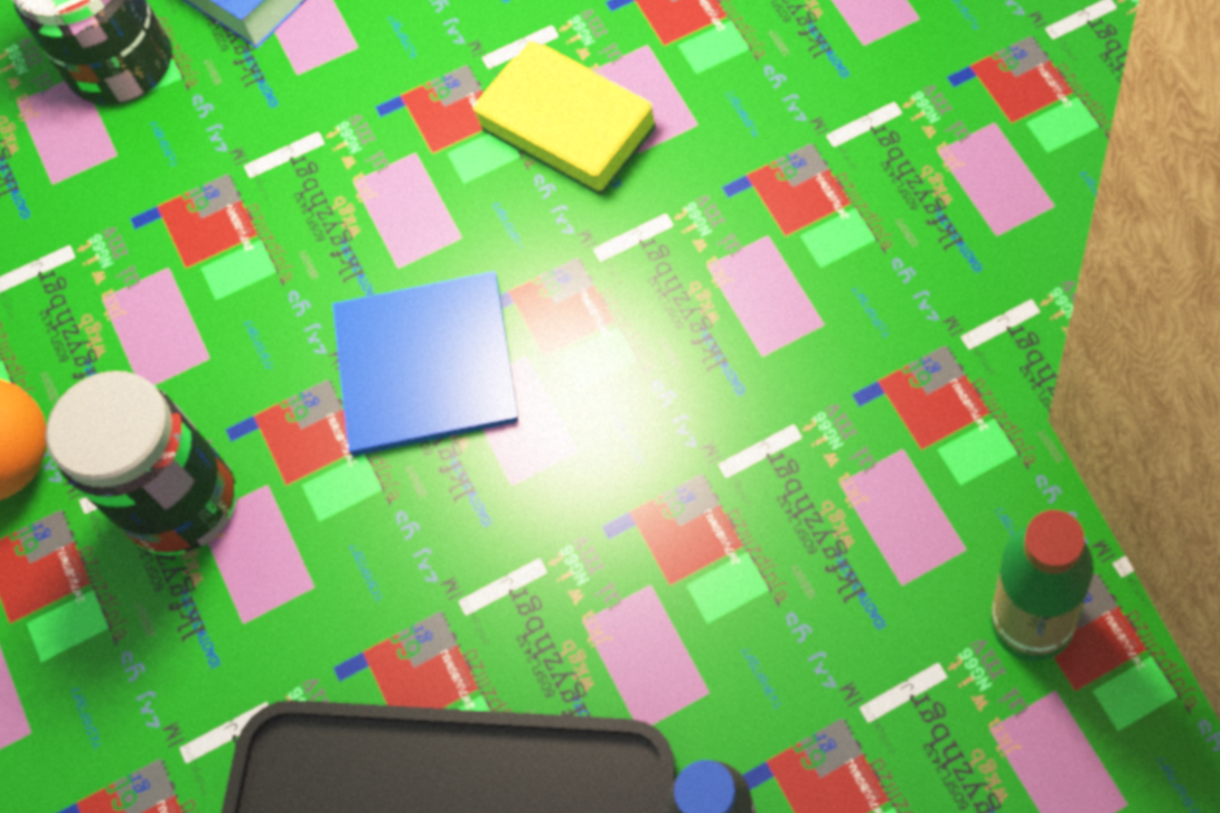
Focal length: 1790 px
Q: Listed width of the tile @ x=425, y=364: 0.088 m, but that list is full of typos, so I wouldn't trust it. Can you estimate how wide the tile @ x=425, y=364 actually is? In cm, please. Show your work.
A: Depth ≈ 110.9 cm
Edges: (341, 380), (507, 347)
Apparent size = √((507 − 341)² + (380 − 347)²) = 169 px
Real size = depth × apparent size ÷ focal length = 110.9 × 169 ÷ 1790 = 10.5 cm
